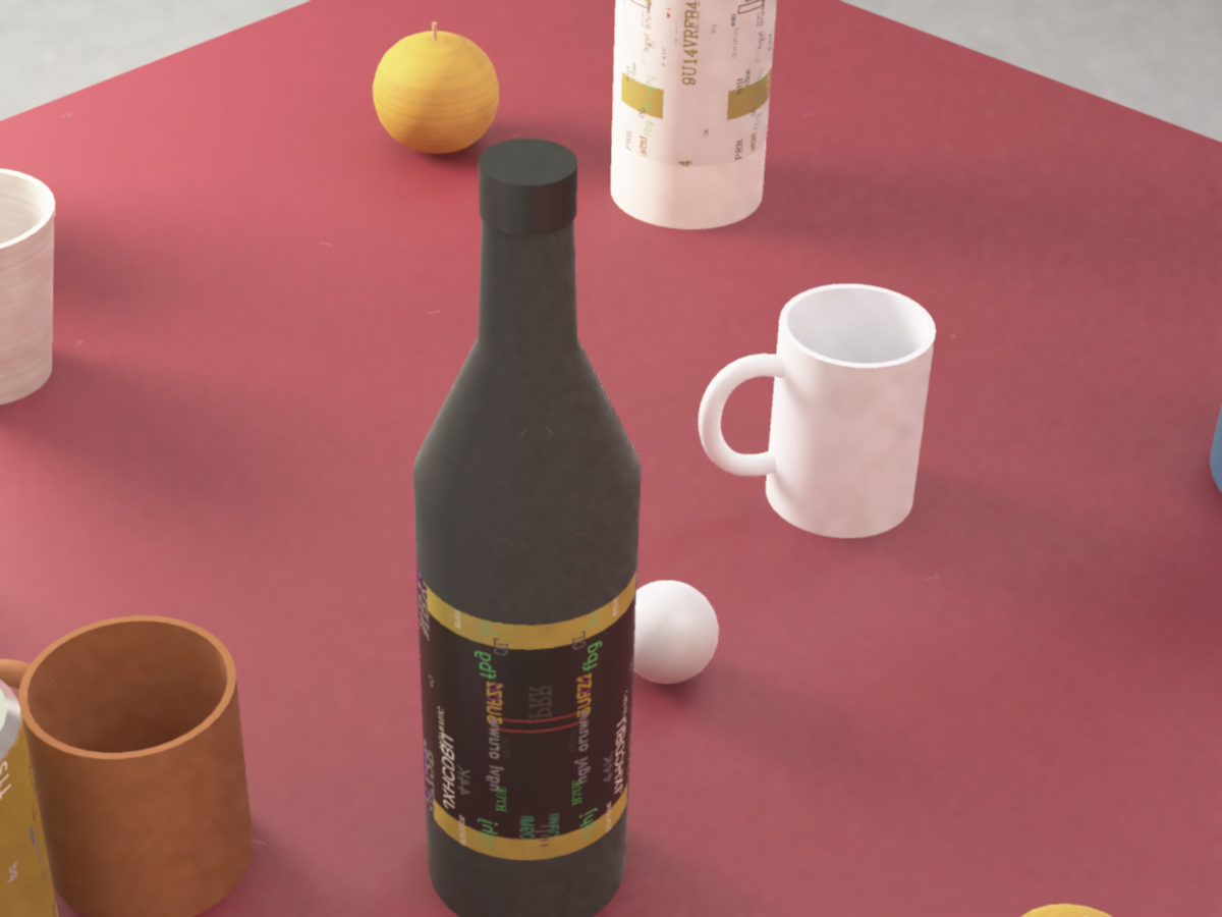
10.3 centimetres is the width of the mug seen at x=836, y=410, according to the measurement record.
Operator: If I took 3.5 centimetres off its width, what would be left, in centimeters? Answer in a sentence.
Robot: That would be 6.8 centimetres.
